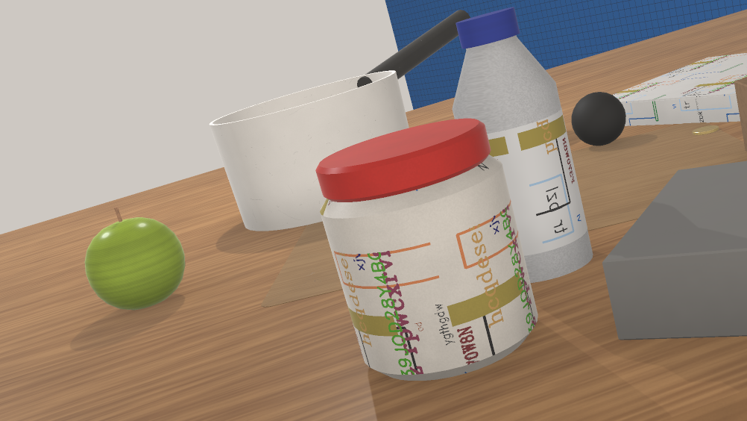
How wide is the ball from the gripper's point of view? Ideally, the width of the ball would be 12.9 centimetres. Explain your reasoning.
Distance ≈ 71.9 cm
Opposite edges: (579, 138), (617, 99)
Size in the image = √((617 - 579)² + (138 - 99)²) = 54 px
Focal length ≈ 910 px
Real size = distance × size in the image / focal length = 71.9 × 54 / 910 = 4.3 cm
